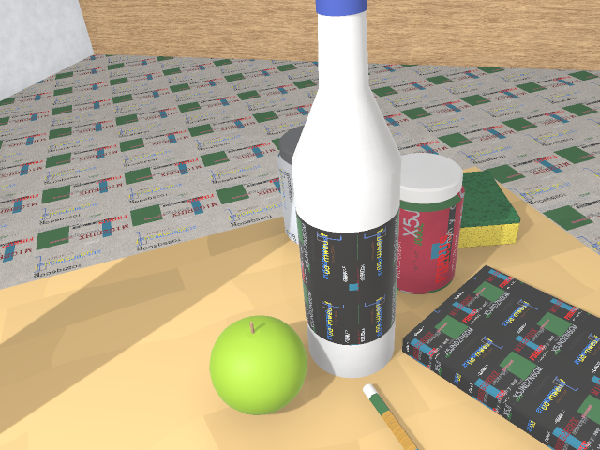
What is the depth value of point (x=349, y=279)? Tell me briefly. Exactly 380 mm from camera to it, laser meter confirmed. The camera is 380 mm from point (x=349, y=279).
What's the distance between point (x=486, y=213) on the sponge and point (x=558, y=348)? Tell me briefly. Straight line: 177 mm.
